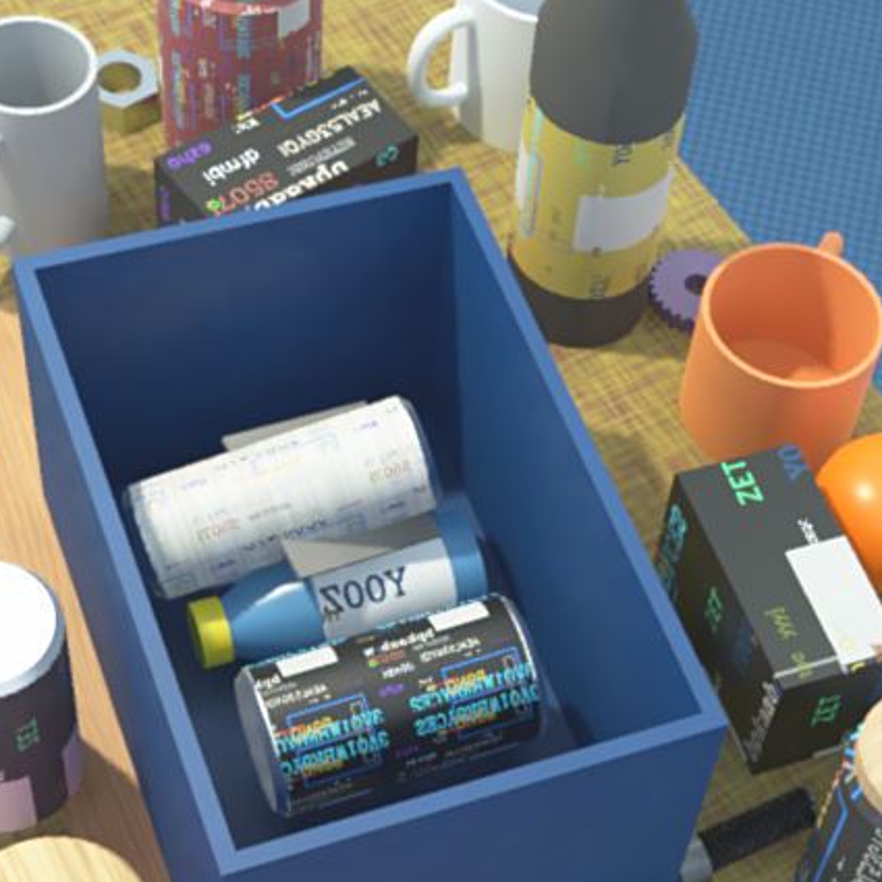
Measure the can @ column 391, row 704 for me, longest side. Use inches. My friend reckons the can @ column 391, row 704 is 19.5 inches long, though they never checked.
~4.9 inches

